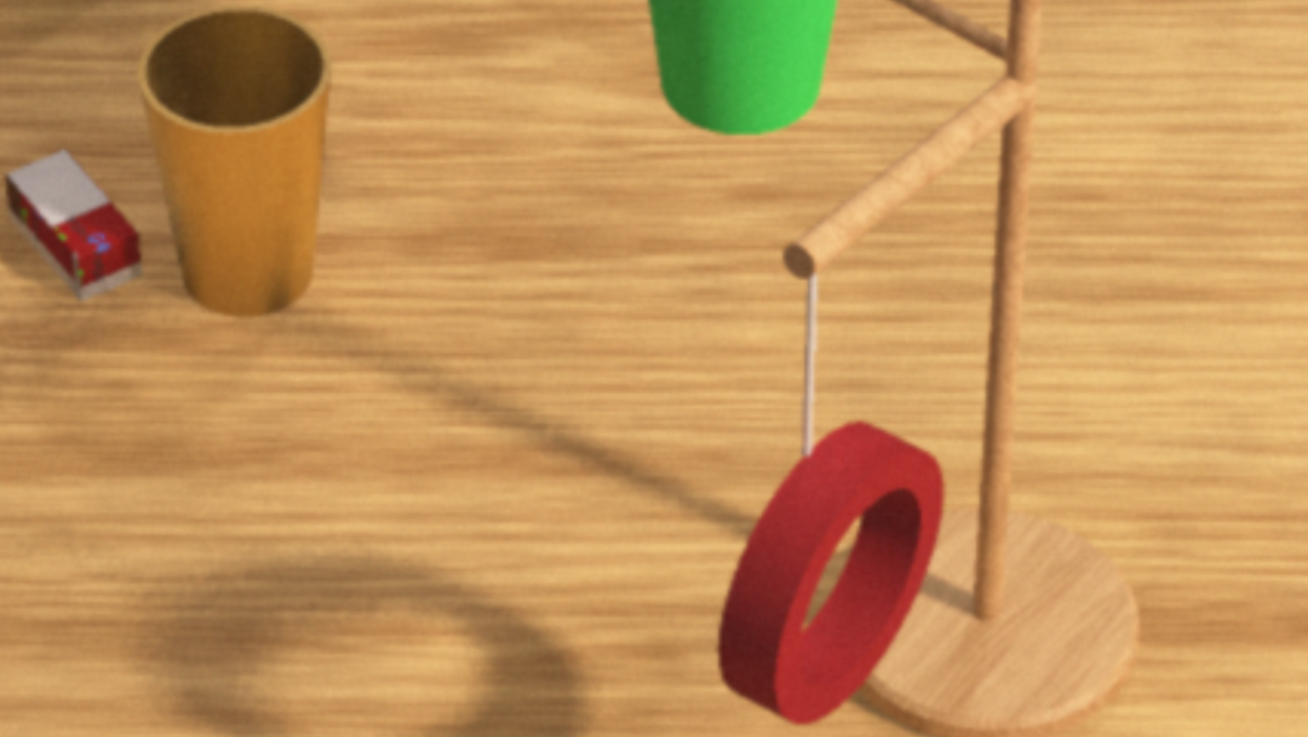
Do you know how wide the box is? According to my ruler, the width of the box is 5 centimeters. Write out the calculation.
Physical span ≈ 5.0 cm (from the question)
Answer: 5.0 cm
